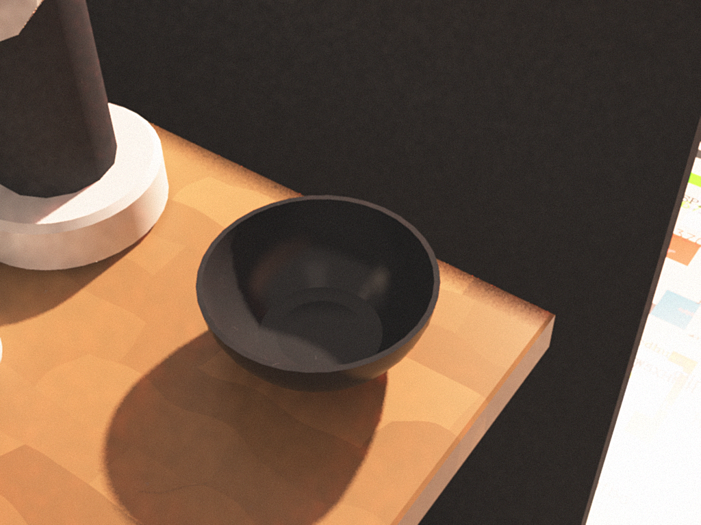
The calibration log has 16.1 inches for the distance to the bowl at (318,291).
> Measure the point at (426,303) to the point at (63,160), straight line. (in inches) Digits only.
6.1
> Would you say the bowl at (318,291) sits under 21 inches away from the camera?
yes
